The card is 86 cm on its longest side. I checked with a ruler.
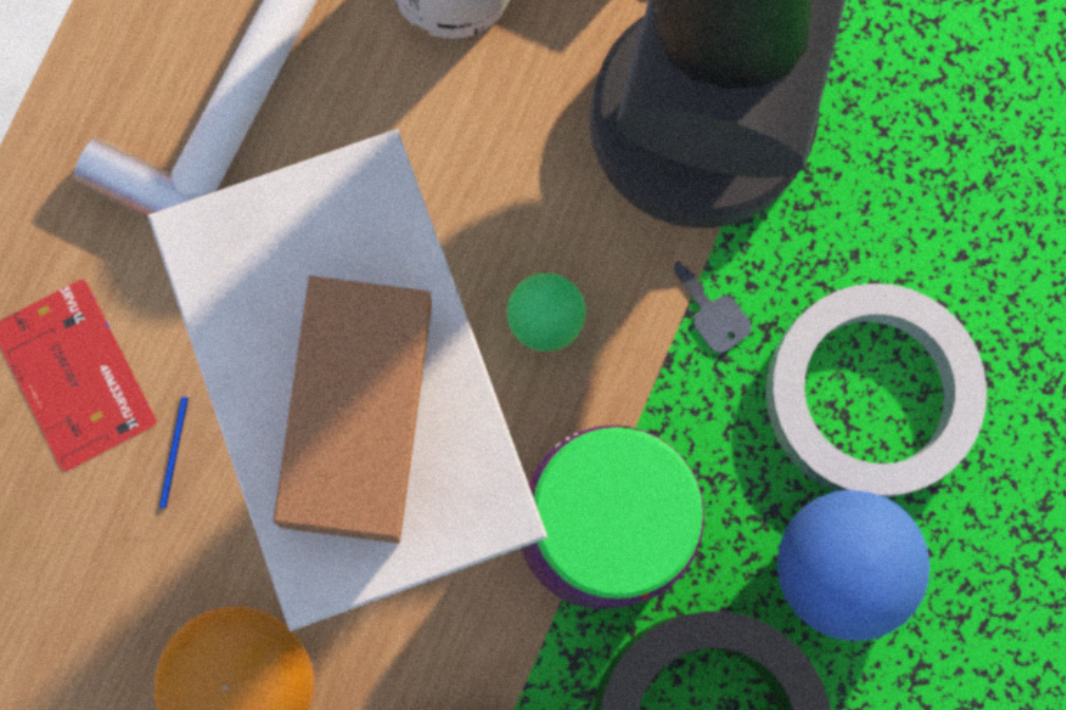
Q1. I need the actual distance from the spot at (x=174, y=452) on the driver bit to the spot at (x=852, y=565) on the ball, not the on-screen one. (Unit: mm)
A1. roughly 341 mm

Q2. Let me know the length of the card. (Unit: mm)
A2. I think there's been a mix-up: it looks like 86 mm, not 86 cm.

